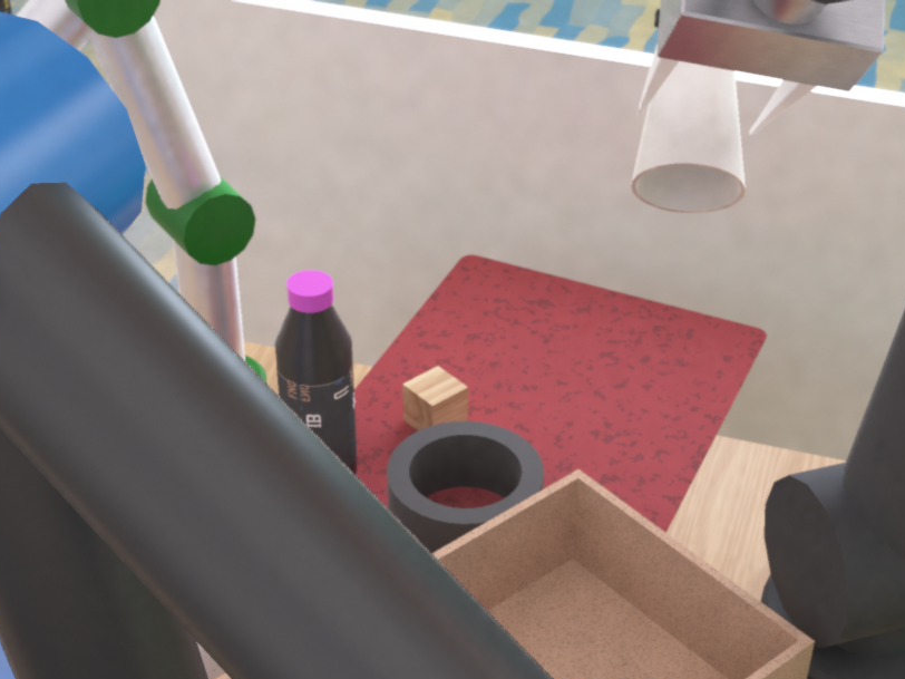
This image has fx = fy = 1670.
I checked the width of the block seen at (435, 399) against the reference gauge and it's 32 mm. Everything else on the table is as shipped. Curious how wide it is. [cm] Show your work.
Physical size = 3.2 cm (as stated)
There's nothing to calculate: the width is 3.2 cm.
